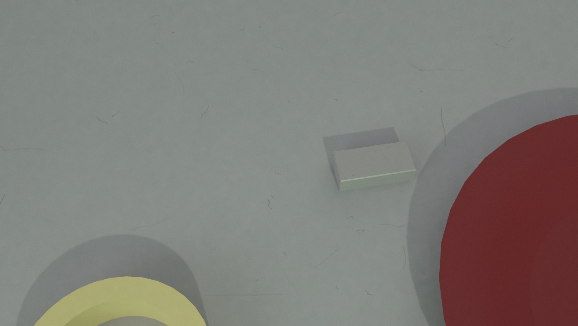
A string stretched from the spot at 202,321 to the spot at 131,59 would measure 22.6 centimetres.
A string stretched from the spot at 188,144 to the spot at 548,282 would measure 24.3 centimetres.
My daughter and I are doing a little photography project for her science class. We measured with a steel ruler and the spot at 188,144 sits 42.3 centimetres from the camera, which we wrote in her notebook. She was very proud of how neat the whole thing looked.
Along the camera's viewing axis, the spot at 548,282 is 35.9 centimetres out.
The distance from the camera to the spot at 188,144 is 42.3 centimetres.
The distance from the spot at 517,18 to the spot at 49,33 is 37 centimetres.
